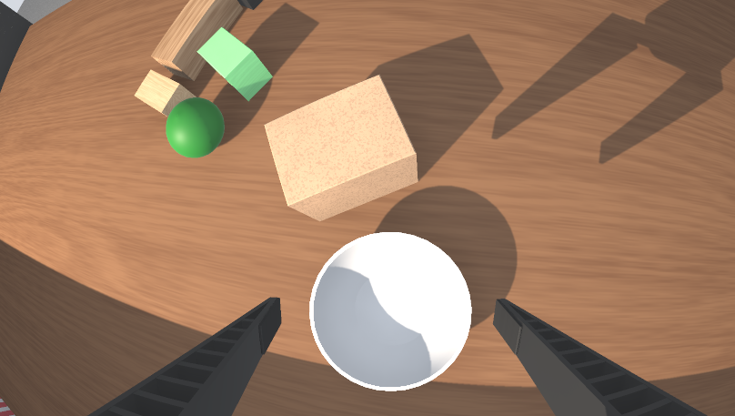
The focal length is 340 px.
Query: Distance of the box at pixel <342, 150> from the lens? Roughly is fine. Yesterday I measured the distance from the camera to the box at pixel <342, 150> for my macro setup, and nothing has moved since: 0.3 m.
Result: 0.3 m.
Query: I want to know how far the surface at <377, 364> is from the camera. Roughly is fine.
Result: 0.34 m.
